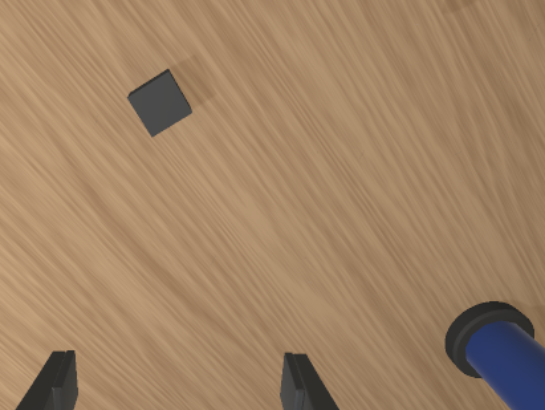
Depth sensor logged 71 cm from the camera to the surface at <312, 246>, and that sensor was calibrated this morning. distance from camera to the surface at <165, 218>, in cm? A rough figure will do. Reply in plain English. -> Measured from the camera, the surface at <165, 218> is 65 cm away.
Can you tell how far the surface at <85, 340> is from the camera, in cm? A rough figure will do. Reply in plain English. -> The range from the camera to the surface at <85, 340> is 69 cm.
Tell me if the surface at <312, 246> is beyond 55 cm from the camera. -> yes
